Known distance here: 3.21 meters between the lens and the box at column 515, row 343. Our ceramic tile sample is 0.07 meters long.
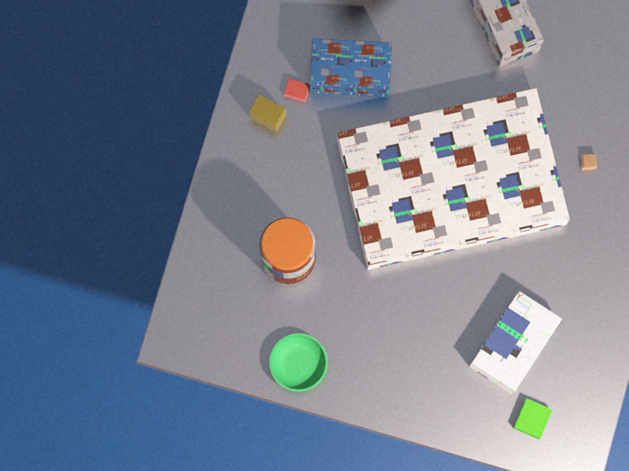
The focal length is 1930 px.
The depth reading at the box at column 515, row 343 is 3.21 meters.
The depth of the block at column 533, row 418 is 3.23 meters.
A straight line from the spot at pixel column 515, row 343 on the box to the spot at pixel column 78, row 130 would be 1.25 meters long.
